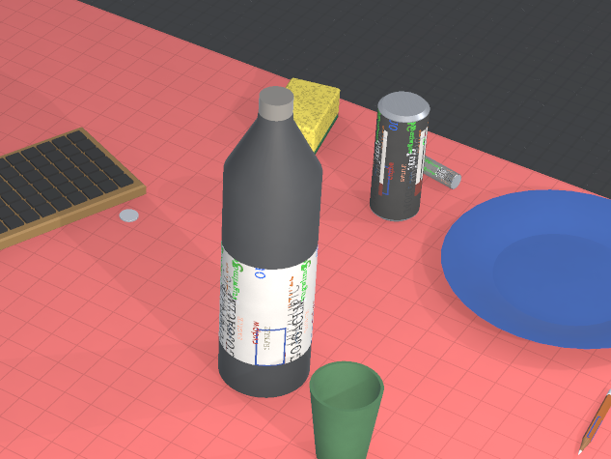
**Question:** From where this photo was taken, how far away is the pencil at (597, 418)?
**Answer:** ~1.82 m

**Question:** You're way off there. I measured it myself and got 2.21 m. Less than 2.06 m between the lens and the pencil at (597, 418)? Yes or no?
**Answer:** no

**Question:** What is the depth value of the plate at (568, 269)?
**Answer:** ~2.43 m

